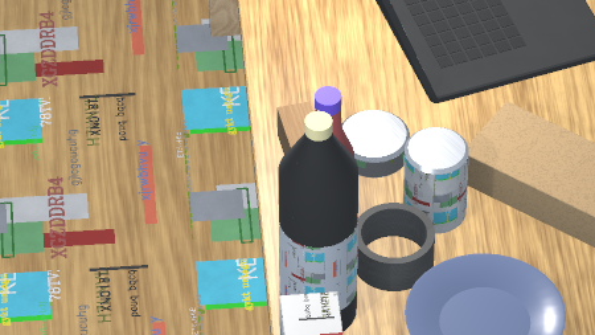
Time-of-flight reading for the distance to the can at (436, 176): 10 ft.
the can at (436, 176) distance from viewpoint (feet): 10
